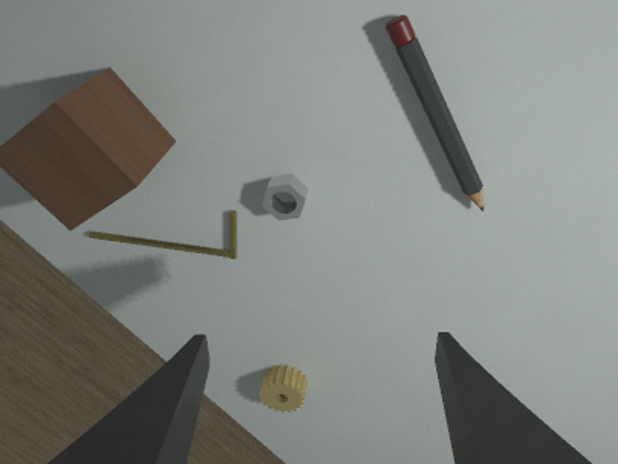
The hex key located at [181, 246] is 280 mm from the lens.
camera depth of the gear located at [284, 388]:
321 mm
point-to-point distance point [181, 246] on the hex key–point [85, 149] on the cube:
89 mm
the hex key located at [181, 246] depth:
280 mm
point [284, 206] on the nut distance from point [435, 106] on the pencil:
90 mm
